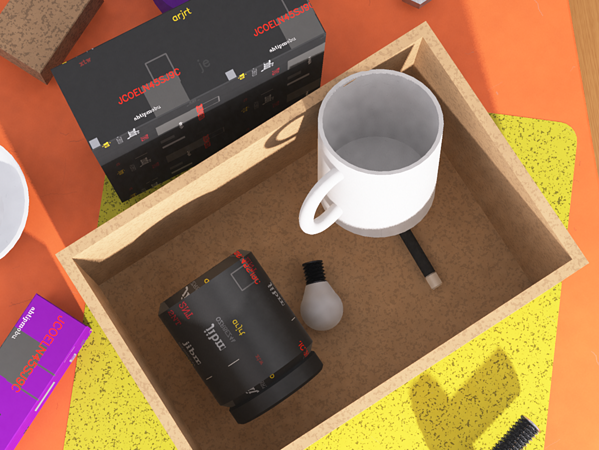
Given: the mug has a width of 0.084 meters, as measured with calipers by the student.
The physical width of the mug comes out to 0.084 meters.
